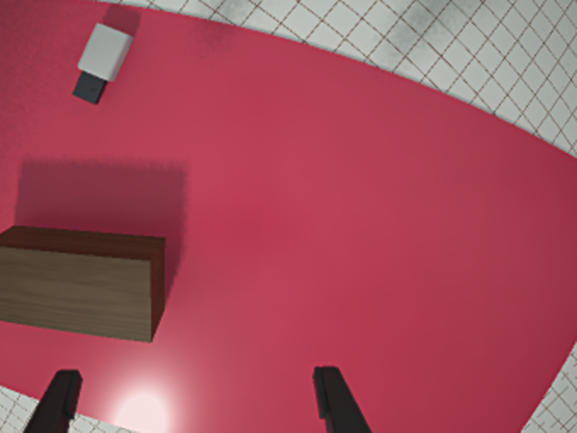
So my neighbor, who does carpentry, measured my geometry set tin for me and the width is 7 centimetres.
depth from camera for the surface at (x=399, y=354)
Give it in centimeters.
about 21.5 cm
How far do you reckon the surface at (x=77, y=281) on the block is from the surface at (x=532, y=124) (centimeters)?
about 22.6 cm
